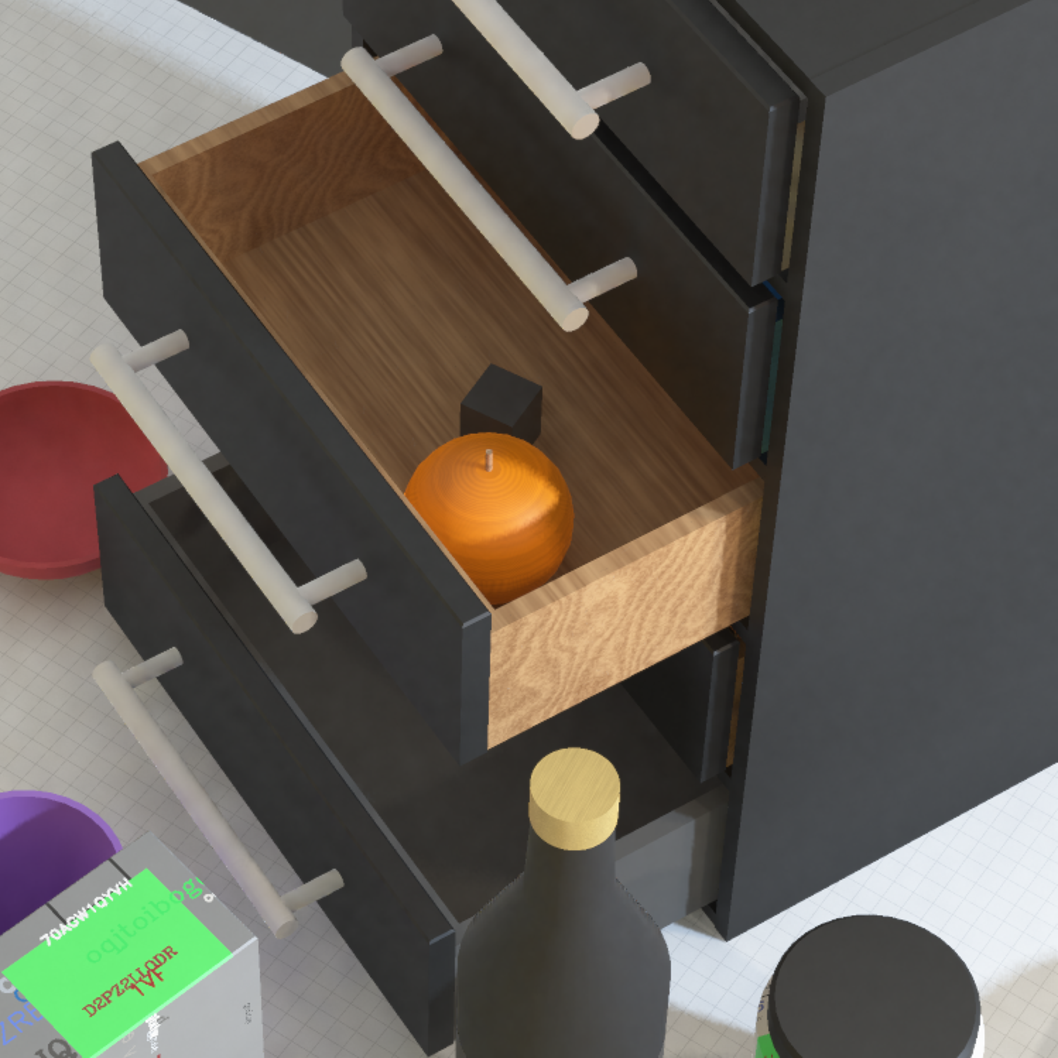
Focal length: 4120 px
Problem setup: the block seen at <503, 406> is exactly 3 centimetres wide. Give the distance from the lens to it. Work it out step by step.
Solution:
Real span ≈ 3.0 cm (your figure)
Opposite edges: (464, 398), (541, 407)
Apparent span = sqrt((541 - 464)^2 + (407 - 398)^2) = 78 px
Distance from the camera = focal length * real span / apparent span = 4120 * 3.0 / 78 = 158.5 cm
